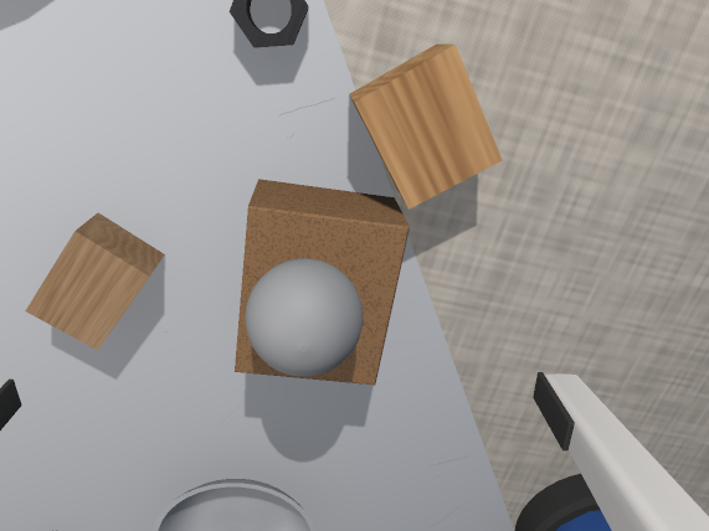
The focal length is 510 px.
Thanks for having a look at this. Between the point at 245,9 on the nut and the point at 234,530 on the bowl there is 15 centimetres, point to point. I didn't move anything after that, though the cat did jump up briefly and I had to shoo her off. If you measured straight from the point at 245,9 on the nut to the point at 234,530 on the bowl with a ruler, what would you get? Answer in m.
That's given as 0.15 meters.
